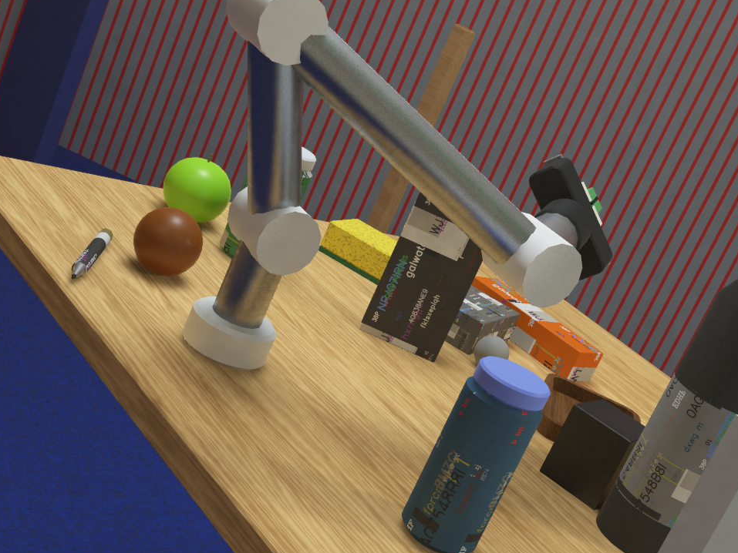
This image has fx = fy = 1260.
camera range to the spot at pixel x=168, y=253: 1199 mm.
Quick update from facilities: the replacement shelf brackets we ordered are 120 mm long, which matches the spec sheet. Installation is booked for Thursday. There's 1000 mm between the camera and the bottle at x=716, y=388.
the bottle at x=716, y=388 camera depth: 1000 mm.
